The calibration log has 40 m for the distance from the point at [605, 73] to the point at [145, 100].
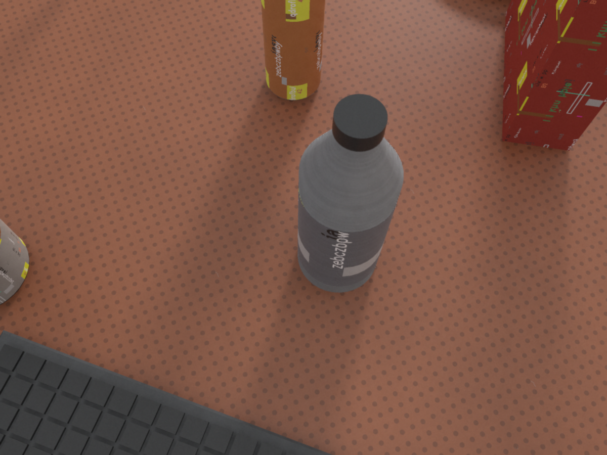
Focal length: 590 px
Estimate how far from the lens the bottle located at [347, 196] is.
approx. 35.4 centimeters
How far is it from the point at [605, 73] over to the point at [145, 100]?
I think there's been a mix-up: it looks like 40.1 centimeters, not 40 m.
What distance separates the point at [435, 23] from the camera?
approx. 61.7 centimeters
